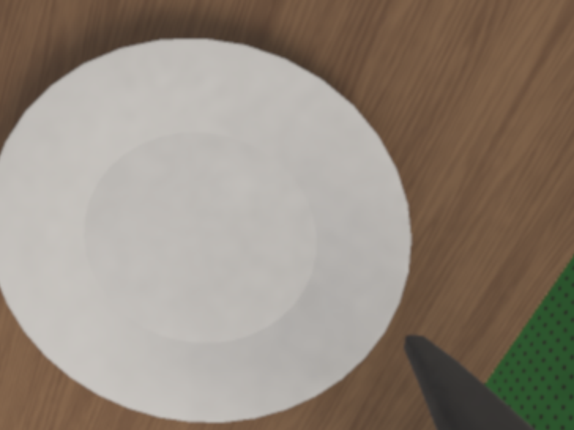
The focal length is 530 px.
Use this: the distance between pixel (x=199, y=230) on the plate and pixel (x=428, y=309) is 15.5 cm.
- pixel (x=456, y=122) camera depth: 30.3 cm
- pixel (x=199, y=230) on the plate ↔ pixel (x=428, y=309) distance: 15.5 cm
